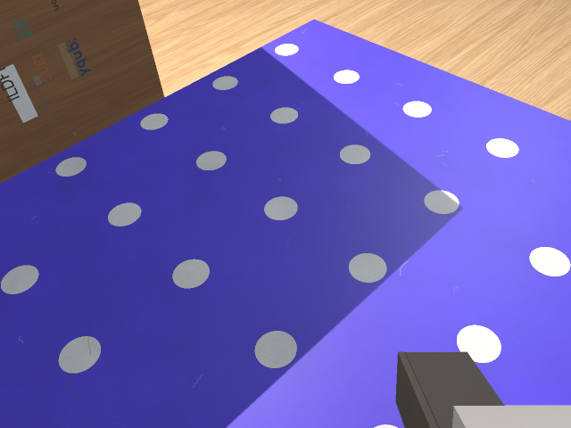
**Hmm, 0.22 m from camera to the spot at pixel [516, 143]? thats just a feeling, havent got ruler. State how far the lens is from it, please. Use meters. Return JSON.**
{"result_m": 0.292}

